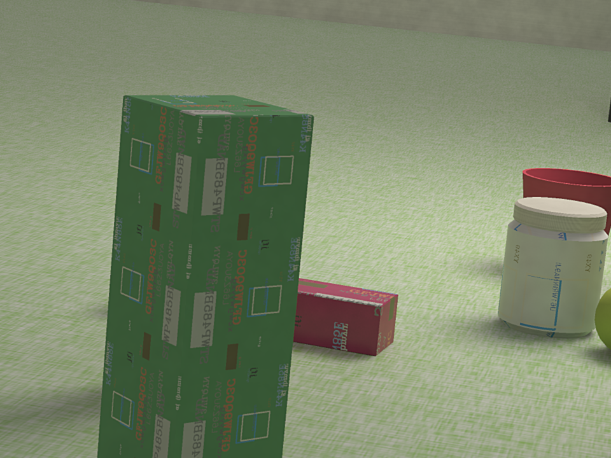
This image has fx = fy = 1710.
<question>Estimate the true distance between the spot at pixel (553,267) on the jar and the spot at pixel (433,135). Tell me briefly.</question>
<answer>45.3 in</answer>
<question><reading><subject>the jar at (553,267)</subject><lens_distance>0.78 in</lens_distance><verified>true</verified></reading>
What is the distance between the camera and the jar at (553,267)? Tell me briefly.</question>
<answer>That 0.78 in doesn't fit this picture. I'd estimate 51.8 in.</answer>
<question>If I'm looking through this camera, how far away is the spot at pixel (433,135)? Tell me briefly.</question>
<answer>The depth is 96.6 in.</answer>
